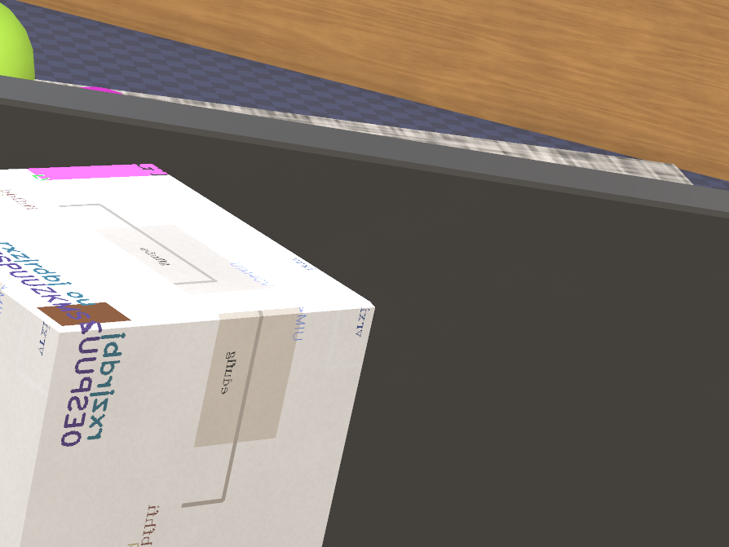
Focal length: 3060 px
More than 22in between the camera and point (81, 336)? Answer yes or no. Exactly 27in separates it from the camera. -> yes
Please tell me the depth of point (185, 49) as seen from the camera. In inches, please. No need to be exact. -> ~206in
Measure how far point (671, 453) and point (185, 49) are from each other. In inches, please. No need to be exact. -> ~166in
